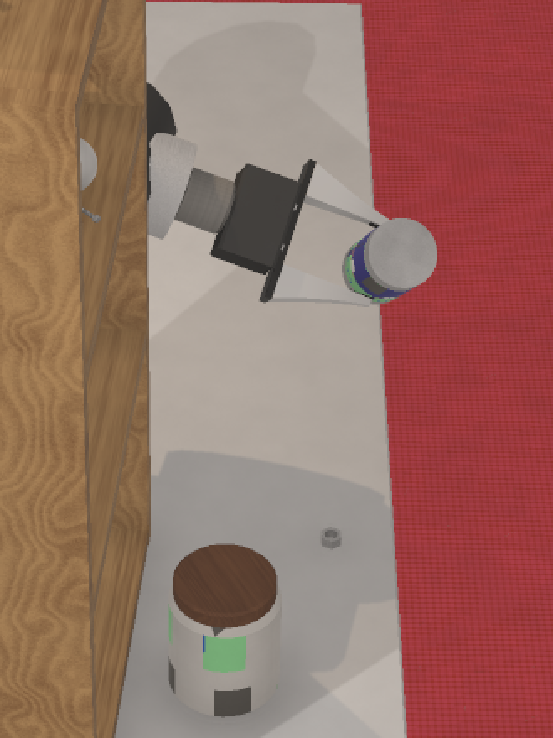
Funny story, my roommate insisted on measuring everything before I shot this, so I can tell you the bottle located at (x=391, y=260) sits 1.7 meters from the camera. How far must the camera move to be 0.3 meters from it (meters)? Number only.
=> 1.4
